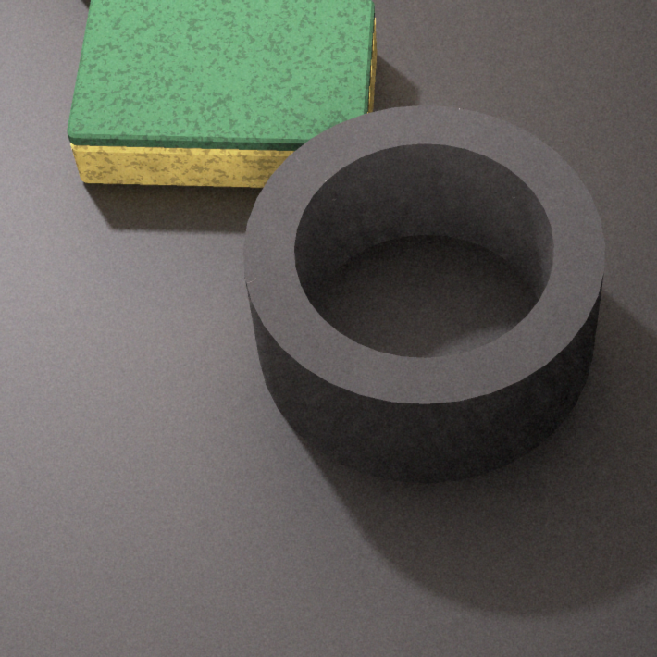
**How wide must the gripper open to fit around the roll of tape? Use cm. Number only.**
10.1

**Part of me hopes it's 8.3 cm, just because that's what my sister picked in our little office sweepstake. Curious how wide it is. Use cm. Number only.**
10.1

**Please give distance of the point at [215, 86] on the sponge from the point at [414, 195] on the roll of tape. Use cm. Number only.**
7.7

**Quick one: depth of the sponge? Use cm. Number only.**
58

